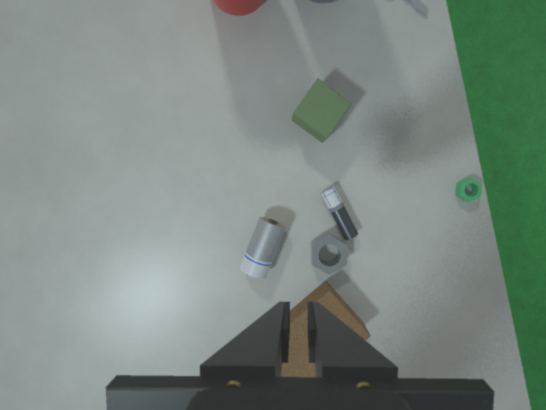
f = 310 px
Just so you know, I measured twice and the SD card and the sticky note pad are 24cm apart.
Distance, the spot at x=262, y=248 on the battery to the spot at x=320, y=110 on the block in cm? 12.5 cm
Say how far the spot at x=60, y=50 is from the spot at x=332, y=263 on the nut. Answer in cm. 30.7 cm
